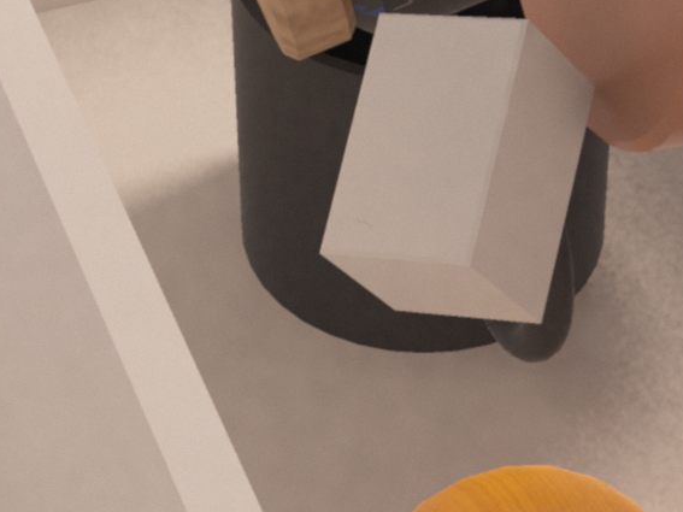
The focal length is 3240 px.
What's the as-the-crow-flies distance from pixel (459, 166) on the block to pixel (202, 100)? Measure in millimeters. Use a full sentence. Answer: The distance from pixel (459, 166) on the block to pixel (202, 100) is 282 millimeters.
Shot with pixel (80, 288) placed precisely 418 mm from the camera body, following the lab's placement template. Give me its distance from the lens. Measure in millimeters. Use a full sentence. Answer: Pixel (80, 288) is at a depth of 418 millimeters.
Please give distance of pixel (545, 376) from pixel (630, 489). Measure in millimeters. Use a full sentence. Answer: A string stretched from pixel (545, 376) to pixel (630, 489) would measure 37 millimeters.
